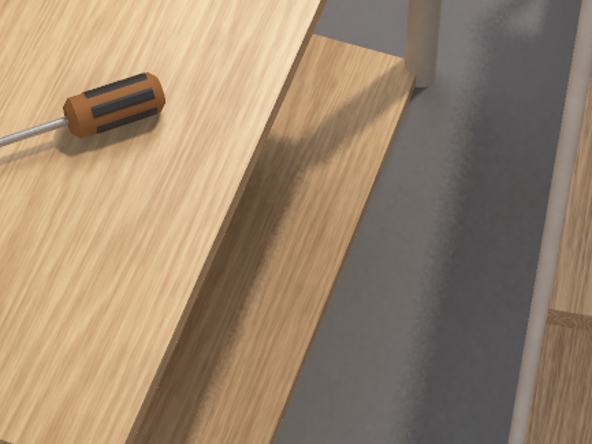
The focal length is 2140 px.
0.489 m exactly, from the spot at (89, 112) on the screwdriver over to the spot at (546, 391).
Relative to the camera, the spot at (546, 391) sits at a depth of 1.526 m.
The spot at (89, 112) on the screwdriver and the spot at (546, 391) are 0.489 m apart.
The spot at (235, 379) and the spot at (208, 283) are 0.083 m apart.
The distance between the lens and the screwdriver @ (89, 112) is 1.179 m.
